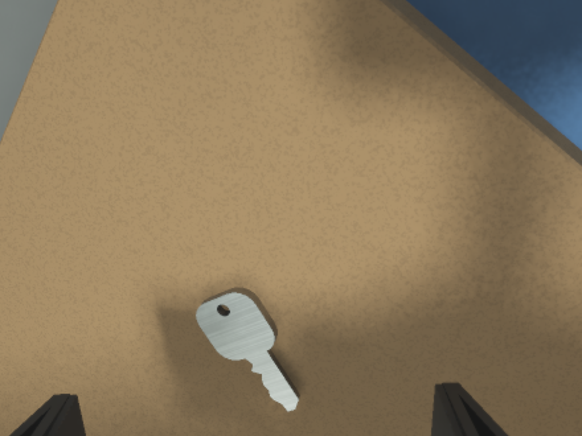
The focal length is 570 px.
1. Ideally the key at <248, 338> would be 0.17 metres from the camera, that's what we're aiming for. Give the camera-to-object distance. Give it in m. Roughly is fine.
0.16
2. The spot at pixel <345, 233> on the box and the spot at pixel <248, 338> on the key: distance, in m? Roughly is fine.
0.04
